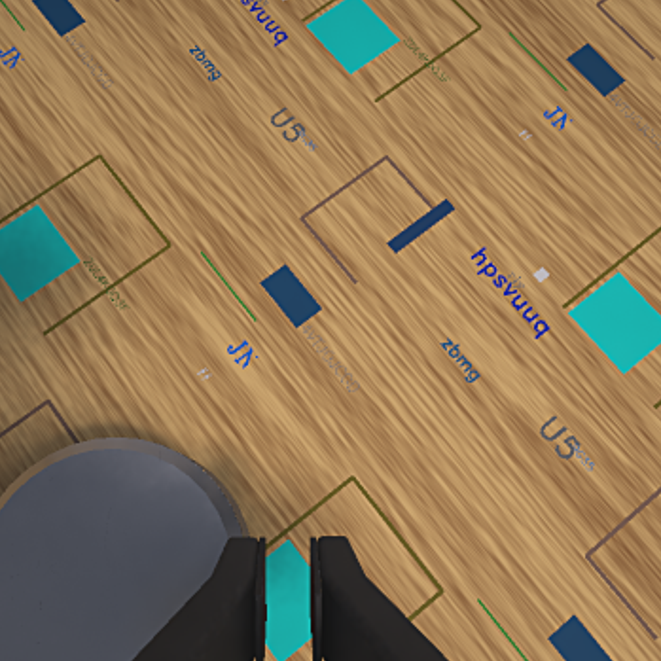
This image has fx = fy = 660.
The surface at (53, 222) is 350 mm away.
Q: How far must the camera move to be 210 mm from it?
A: It works out to 140 mm.
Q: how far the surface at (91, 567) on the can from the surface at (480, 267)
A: Straight line: 238 mm.
